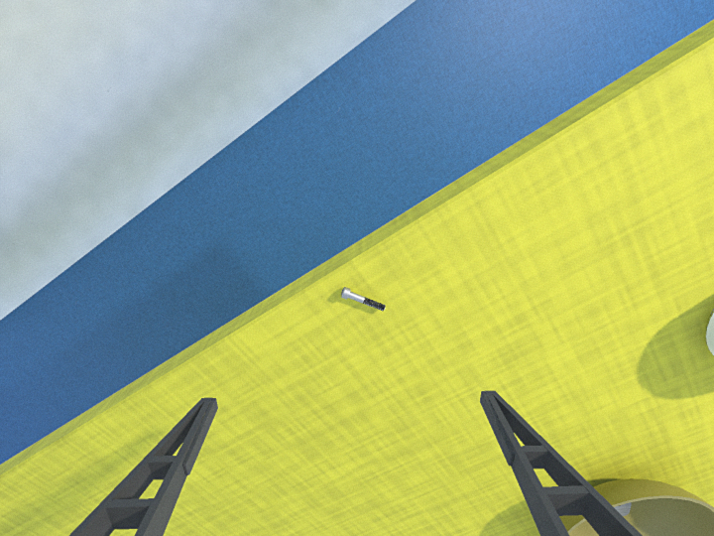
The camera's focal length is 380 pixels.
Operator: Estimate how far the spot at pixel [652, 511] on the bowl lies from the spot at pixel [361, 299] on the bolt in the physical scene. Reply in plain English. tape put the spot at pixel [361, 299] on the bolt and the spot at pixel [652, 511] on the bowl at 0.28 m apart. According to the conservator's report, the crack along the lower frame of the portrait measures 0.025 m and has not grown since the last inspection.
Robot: As the crow flies, the spot at pixel [361, 299] on the bolt to the spot at pixel [652, 511] on the bowl is 0.28 m.
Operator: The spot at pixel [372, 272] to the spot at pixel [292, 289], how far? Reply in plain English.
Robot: Straight-line distance, the spot at pixel [372, 272] to the spot at pixel [292, 289]: 0.049 m.
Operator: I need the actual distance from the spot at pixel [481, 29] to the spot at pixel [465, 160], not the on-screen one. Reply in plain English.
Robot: Taking depth into account, the spot at pixel [481, 29] and the spot at pixel [465, 160] are 0.241 m apart.
